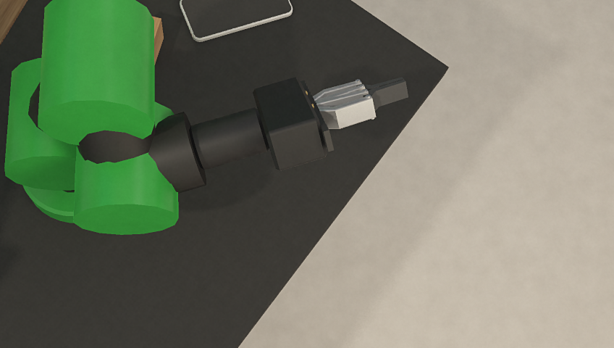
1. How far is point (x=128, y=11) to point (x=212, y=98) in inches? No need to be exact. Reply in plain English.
The 3D distance between point (x=128, y=11) and point (x=212, y=98) comes to 12 inches.
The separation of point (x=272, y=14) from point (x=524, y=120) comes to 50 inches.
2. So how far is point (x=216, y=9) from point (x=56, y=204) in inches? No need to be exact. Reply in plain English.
The segment joining point (x=216, y=9) and point (x=56, y=204) has a length of 13 inches.
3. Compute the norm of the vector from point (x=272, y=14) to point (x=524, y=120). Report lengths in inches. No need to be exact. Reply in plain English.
Taking depth into account, point (x=272, y=14) and point (x=524, y=120) are 50 inches apart.
